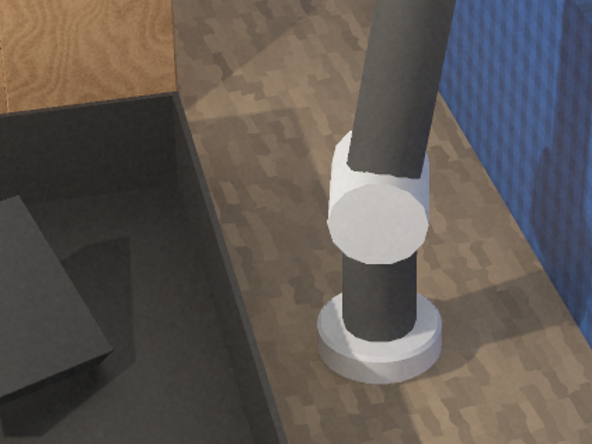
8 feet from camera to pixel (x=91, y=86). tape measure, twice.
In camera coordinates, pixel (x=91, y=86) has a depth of 8 feet.
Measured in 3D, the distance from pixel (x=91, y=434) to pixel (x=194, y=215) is 1 foot.
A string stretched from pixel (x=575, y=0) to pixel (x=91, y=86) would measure 2 feet.
